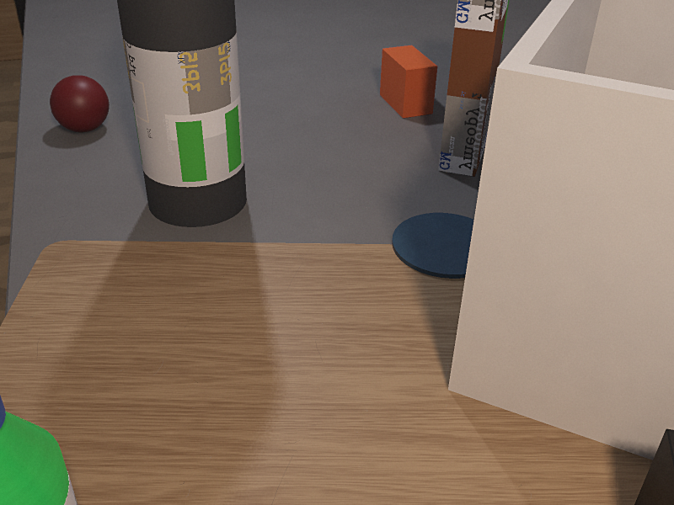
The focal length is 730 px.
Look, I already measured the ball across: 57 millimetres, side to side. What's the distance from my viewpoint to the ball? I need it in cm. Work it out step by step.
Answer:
Real span = 5.7 cm (as stated)
Edges: (50, 103), (109, 103)
Span in pixels = 109 - 50 = 59 px
Depth = focal length * real span / span in pixels = 730 * 5.7 / 59 = 70.5 cm
